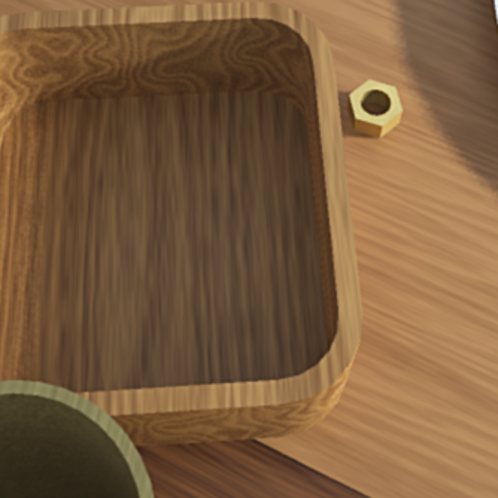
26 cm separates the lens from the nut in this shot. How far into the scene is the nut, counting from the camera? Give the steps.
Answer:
Depth ~ 26.0 cm (your figure)
No estimate is needed, so the answer is 26.0 cm.
